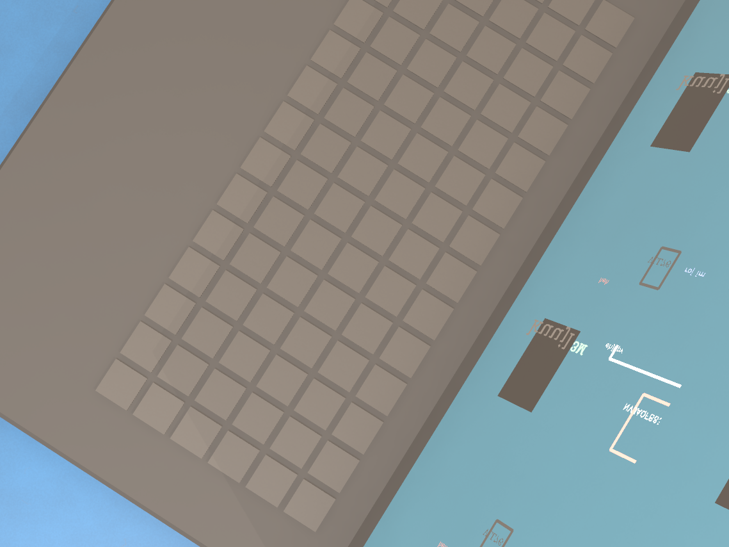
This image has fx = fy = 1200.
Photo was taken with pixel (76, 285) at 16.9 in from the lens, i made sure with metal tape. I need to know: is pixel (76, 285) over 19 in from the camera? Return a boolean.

False

